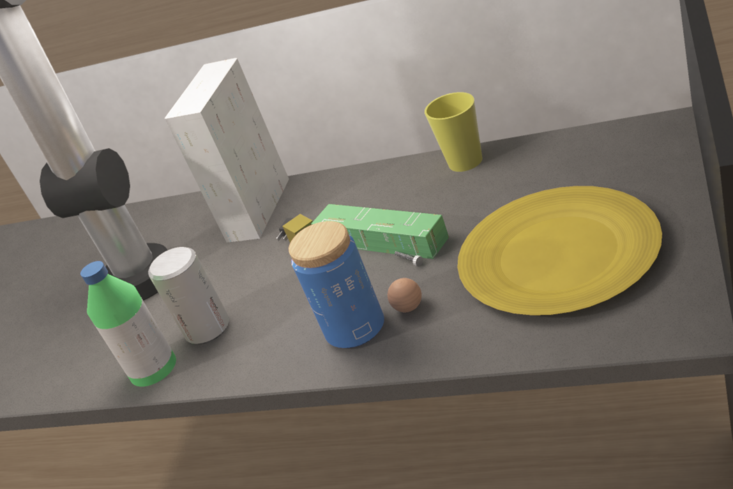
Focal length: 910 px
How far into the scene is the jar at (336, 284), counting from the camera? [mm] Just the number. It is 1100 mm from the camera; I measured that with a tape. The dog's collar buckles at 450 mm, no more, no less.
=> 1100
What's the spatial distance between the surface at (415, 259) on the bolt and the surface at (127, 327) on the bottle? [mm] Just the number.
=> 392
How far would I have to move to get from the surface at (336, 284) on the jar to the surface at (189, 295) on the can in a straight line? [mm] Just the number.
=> 234
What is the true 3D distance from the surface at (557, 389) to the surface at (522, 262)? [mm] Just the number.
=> 895
